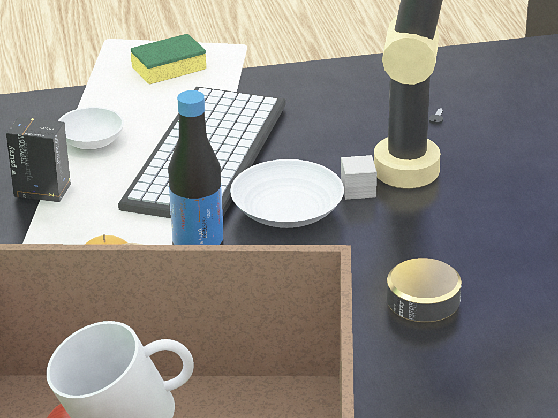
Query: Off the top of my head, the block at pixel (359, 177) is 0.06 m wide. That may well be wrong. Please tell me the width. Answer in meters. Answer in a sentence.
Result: The true width of the block at pixel (359, 177) is 0.05 m.
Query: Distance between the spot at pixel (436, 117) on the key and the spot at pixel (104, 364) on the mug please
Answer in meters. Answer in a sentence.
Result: A straight line from the spot at pixel (436, 117) on the key to the spot at pixel (104, 364) on the mug would be 0.79 m long.
